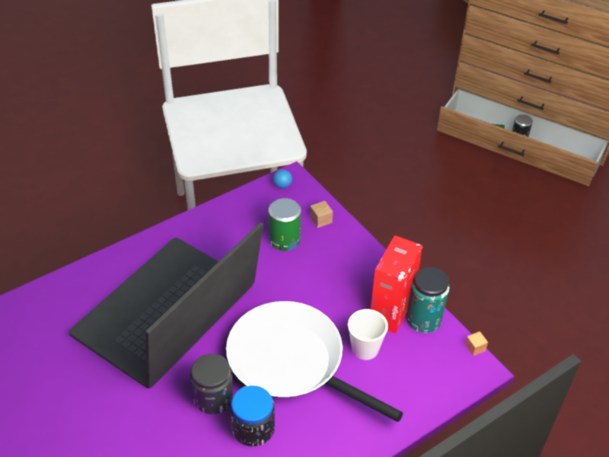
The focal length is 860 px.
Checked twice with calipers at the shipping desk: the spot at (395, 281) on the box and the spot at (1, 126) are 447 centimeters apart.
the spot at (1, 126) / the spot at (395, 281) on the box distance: 447 centimeters.
